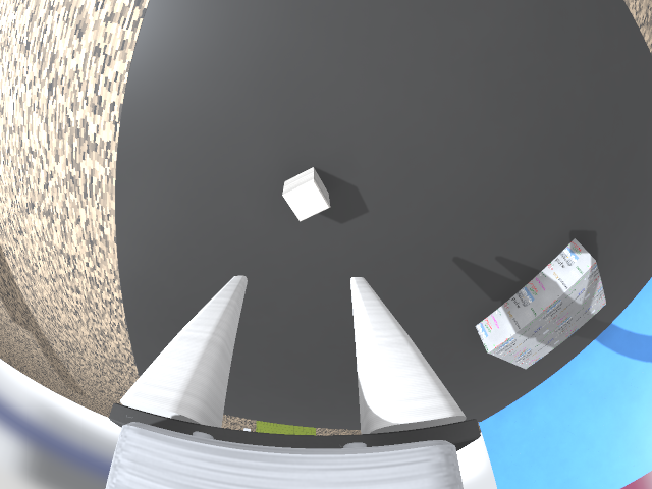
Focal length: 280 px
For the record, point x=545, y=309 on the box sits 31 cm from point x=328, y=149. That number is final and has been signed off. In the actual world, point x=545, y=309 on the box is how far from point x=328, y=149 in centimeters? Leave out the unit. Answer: 31
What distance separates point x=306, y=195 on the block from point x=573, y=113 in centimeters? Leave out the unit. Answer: 26
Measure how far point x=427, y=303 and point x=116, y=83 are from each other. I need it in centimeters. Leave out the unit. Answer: 101
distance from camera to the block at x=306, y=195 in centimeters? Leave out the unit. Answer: 19
